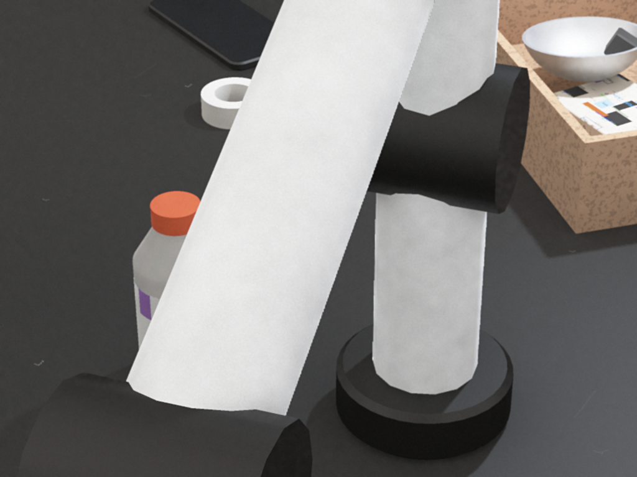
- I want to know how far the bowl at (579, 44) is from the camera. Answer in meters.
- 1.37 m or so.
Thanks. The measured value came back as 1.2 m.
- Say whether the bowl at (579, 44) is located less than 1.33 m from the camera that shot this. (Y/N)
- Y
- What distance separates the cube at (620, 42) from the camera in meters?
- 1.15 m from the camera.
